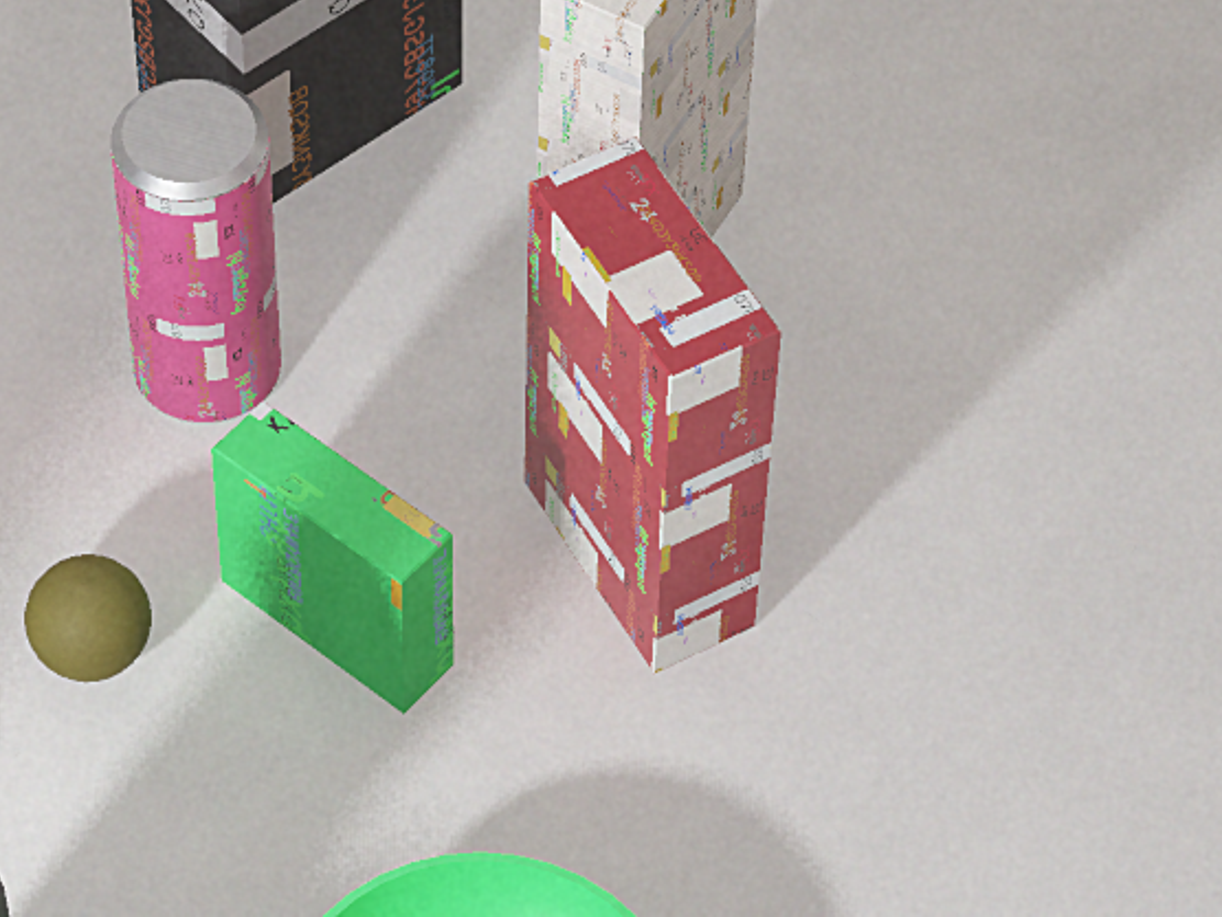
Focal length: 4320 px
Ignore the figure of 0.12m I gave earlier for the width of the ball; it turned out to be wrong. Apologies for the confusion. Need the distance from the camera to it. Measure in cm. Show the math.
Physical size ≈ 4.2 cm
Opposite edges: (25, 617), (150, 617)
Size in pixels = 150 − 25 = 125 px
Depth = focal length × physical size / size in pixels = 4320 × 4.2 / 125 = 145.2 cm
